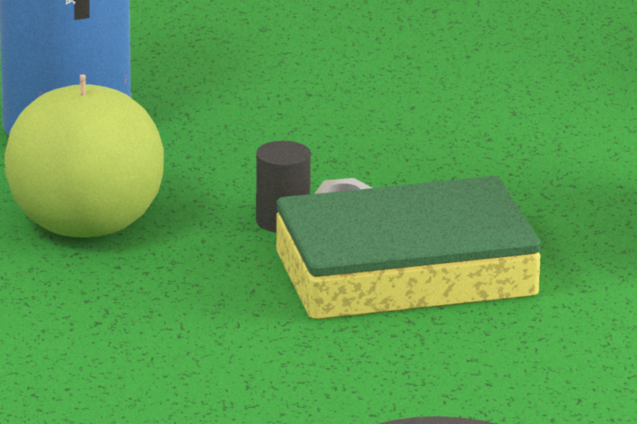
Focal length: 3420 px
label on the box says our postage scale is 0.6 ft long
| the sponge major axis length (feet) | 0.4 |
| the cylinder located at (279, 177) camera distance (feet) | 5.4 |
